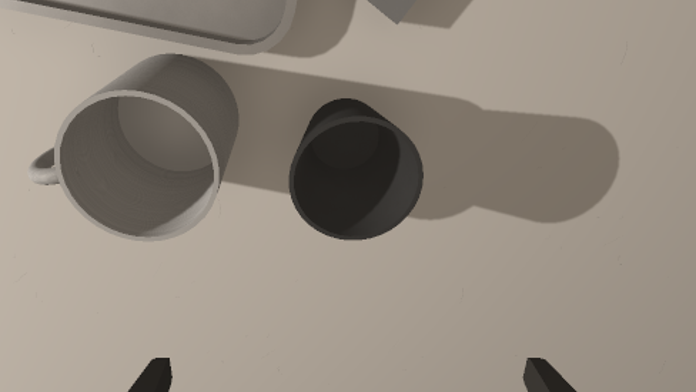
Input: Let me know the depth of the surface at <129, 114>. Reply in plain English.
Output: I'd estimate 0.36 m.
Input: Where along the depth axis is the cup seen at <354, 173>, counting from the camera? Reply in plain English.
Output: Looks like 0.39 m.
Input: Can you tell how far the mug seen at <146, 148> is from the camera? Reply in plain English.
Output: Approximately 0.38 m.
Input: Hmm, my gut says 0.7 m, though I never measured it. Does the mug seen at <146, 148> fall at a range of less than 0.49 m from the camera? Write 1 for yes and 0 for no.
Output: 1
